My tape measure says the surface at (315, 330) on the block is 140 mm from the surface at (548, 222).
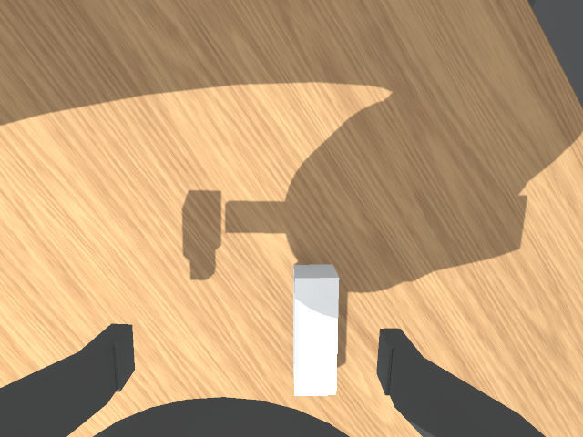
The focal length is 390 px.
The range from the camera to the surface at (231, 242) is 207 mm.
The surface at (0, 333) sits 212 mm from the camera.
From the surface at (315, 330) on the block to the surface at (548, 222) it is 140 mm.
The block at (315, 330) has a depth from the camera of 194 mm.
